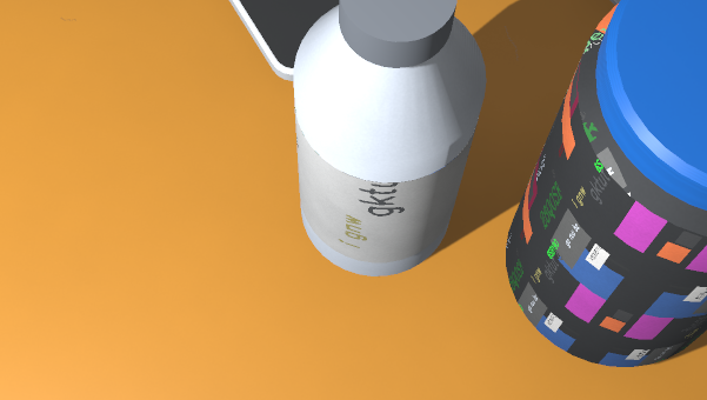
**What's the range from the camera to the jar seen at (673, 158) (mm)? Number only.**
257

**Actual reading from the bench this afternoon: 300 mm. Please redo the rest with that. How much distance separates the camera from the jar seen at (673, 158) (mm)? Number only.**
300

